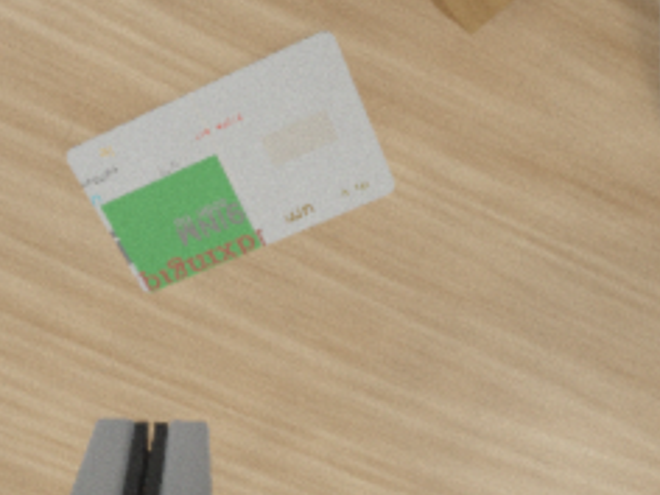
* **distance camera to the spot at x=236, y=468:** 29 cm.
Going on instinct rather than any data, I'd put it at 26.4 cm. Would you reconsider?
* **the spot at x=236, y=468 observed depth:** 29 cm.
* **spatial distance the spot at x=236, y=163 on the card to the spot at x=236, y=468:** 11.8 cm.
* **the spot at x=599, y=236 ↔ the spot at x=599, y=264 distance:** 1 cm.
